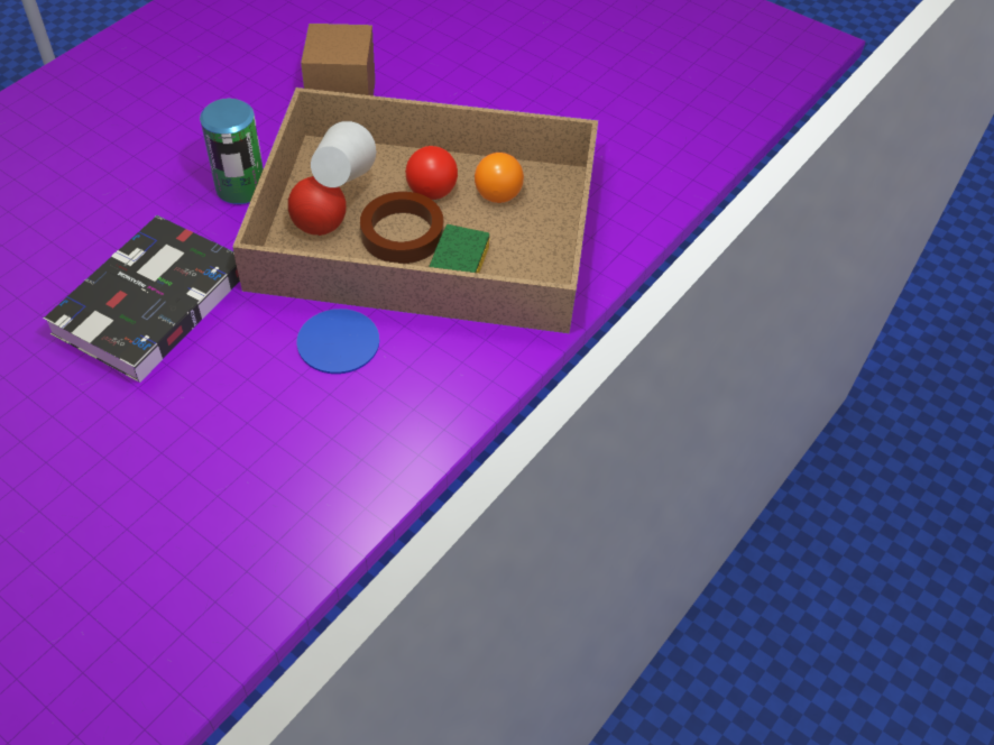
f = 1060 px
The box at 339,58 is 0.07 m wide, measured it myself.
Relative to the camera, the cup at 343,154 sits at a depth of 0.92 m.
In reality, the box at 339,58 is 0.07 m wide.
